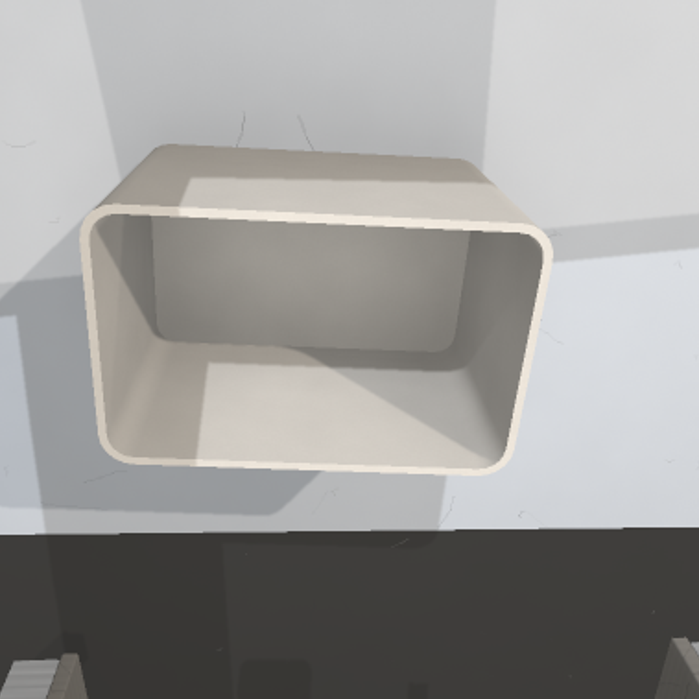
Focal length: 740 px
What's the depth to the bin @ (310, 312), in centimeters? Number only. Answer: 27.3
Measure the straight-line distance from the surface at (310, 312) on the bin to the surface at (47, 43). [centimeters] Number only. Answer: 12.2
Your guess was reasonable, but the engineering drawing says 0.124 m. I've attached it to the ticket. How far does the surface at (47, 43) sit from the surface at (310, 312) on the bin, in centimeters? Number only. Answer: 12.4
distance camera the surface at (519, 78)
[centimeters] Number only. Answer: 25.1
